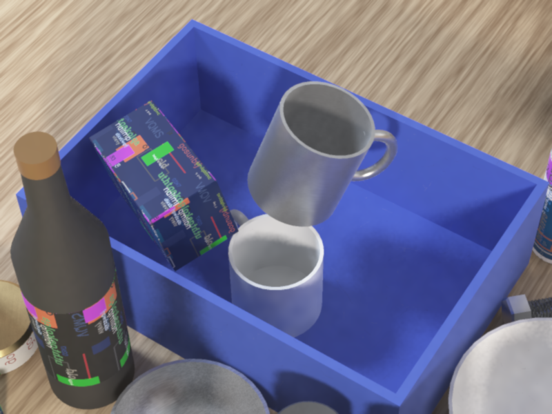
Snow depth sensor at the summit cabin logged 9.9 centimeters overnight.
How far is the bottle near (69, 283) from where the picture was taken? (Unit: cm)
91.6

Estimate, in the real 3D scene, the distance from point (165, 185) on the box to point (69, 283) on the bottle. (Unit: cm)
15.1

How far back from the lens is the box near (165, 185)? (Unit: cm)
103.1

